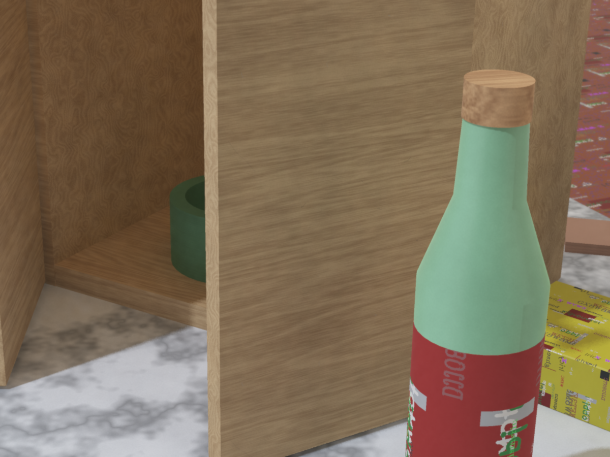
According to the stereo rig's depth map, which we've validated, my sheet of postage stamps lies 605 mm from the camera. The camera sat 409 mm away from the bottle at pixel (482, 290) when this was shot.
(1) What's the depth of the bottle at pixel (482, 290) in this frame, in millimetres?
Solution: 409 mm.
